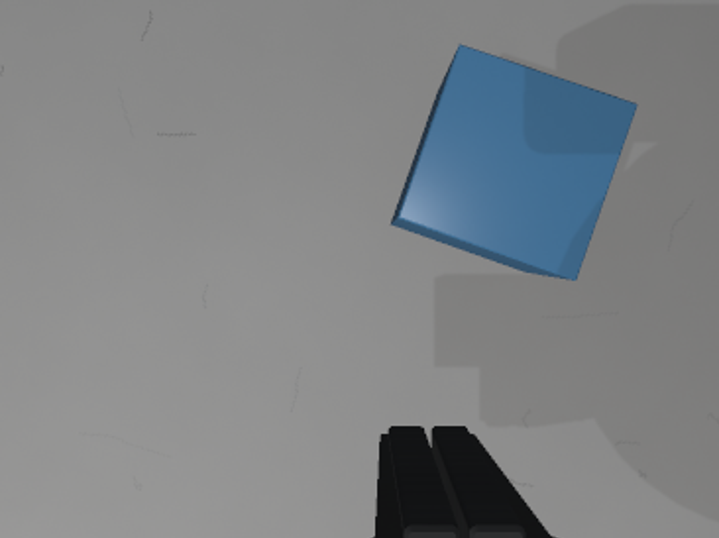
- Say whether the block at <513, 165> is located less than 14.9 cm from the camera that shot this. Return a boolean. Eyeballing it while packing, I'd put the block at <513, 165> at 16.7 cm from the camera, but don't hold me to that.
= true
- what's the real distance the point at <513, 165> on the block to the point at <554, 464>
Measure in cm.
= 9
